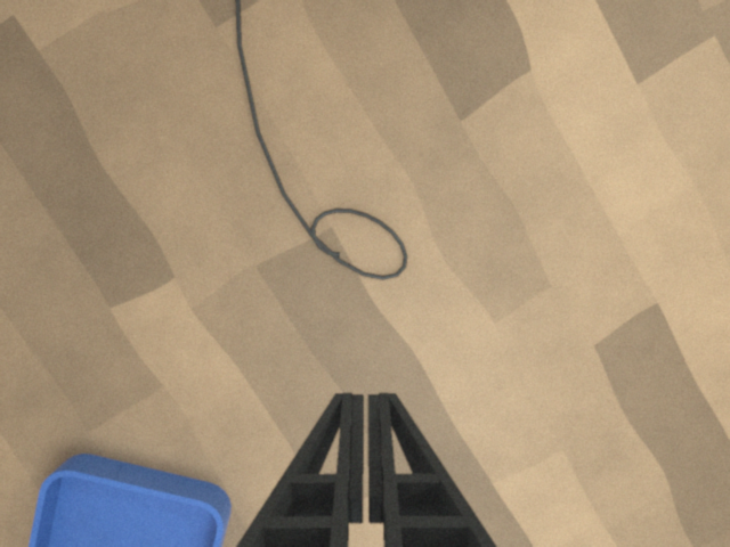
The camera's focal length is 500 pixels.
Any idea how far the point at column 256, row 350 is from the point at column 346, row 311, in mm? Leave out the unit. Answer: 64
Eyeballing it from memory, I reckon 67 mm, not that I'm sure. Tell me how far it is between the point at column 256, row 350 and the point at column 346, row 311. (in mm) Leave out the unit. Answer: 64
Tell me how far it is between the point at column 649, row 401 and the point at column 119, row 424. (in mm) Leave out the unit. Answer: 355
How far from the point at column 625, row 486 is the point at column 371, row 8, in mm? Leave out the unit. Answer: 355
